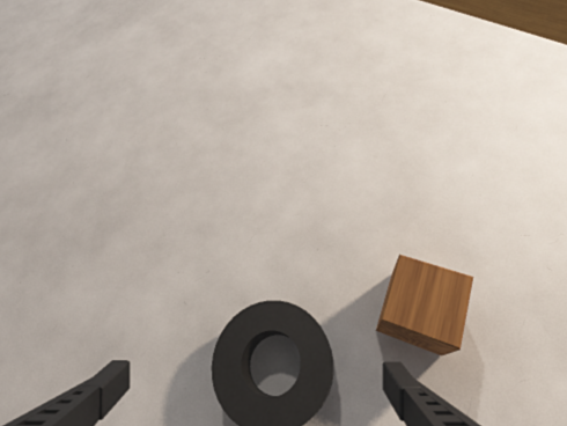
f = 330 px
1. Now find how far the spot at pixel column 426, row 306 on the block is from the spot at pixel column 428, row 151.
12.6 centimeters
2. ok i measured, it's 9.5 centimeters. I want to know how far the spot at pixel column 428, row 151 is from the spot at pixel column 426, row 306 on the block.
9.5 centimeters
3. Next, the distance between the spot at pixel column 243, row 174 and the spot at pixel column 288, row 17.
14.4 centimeters
